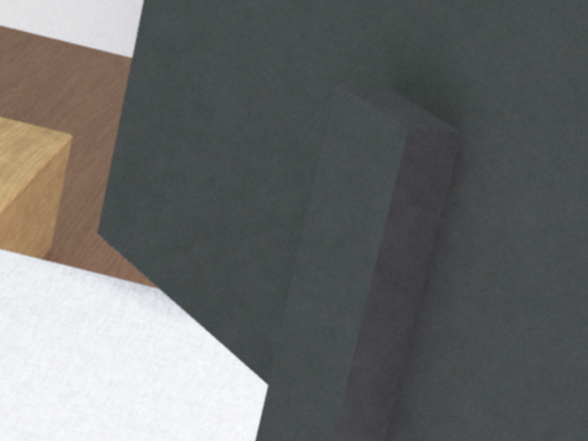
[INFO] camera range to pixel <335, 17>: 954 mm
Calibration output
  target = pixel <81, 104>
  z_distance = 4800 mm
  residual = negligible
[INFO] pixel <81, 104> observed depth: 4800 mm
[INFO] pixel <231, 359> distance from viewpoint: 1370 mm
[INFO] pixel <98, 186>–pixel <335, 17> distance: 3345 mm
